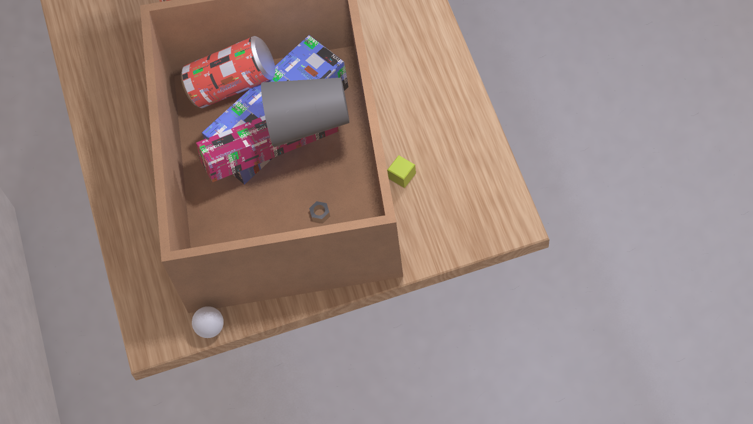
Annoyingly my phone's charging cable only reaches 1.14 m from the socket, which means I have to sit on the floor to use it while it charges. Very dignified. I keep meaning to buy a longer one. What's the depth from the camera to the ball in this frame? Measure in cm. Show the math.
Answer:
True size ≈ 4.1 cm
Edges: (193, 329), (221, 315)
Size in pixels = sqrt((221 - 193)^2 + (329 - 315)^2) = 31 px
Focal length ≈ 1310 px
Depth = focal length * true size / size in pixels = 1310 * 4.1 / 31 = 173.3 cm
